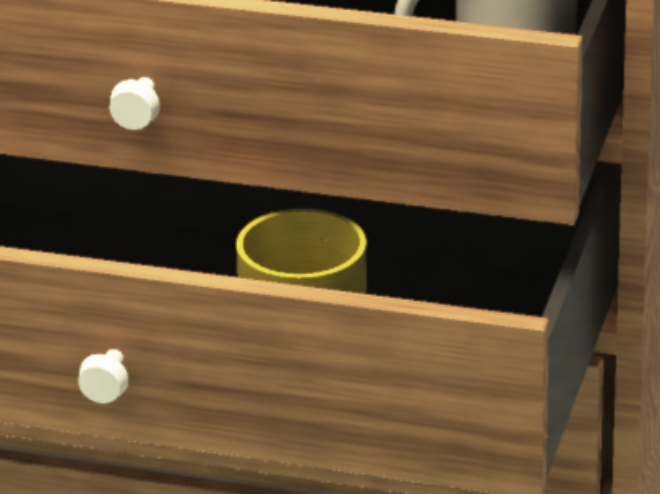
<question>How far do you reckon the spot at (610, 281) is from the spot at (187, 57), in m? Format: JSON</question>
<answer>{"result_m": 0.3}</answer>
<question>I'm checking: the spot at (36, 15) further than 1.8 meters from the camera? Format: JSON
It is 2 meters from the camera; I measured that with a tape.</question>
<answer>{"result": true}</answer>
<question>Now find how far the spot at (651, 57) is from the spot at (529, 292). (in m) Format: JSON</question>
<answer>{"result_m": 0.2}</answer>
